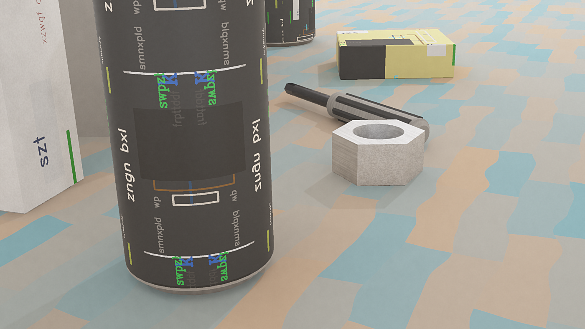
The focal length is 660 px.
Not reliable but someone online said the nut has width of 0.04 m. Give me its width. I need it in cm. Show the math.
Distance ~ 31.7 cm
Endpoints: (332, 153), (424, 152)
Apparent span = sqrt((424 - 332)**2 + (153 - 152)**2) = 92 px
Actual span = distance * apparent span / focal length = 31.7 * 92 / 660 = 4.4 cm
